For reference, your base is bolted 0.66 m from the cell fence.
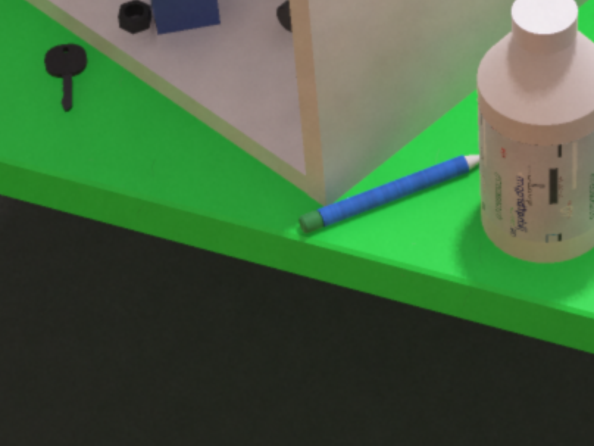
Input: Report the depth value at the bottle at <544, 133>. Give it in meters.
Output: 1.31 m
